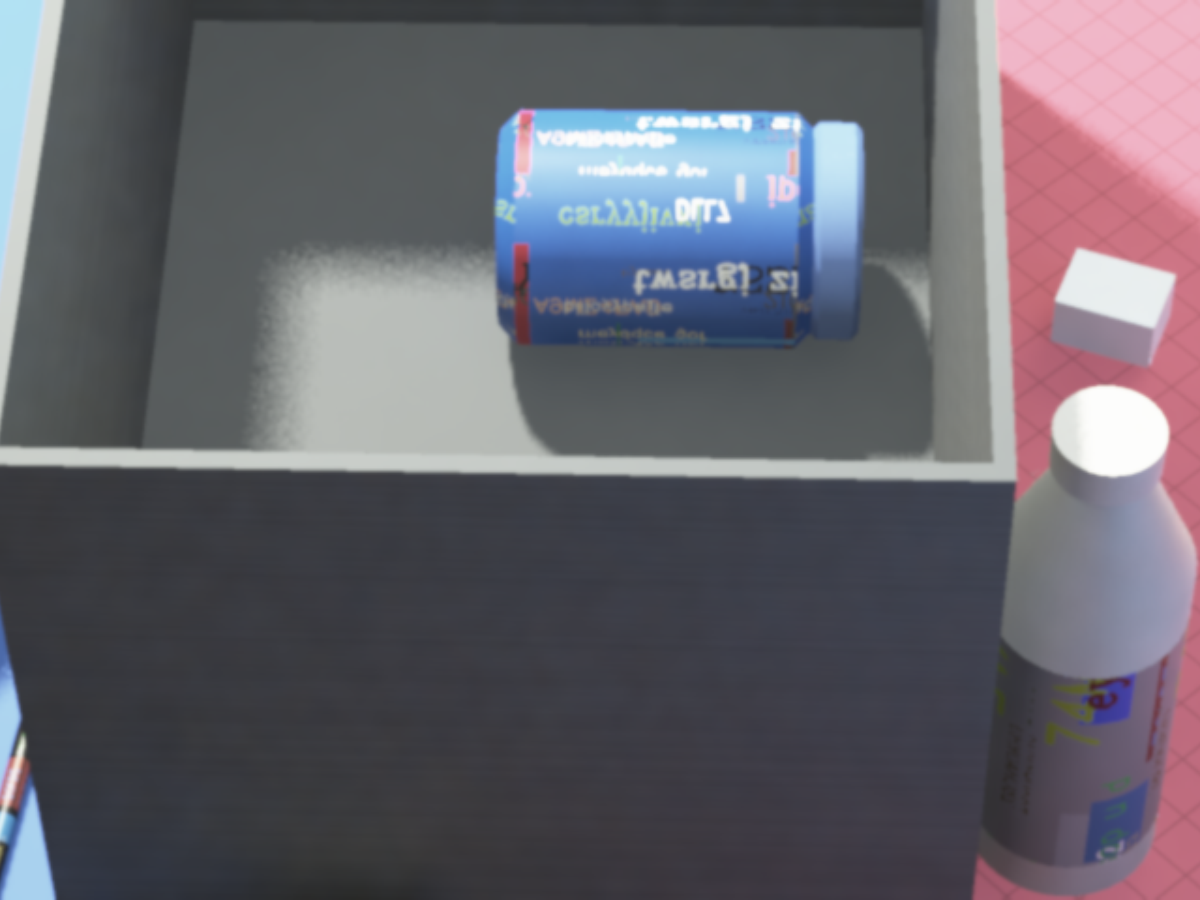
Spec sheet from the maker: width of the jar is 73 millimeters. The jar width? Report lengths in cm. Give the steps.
Actual size = 7.3 cm, as given
No estimate is needed, so the answer is 7.3 cm.
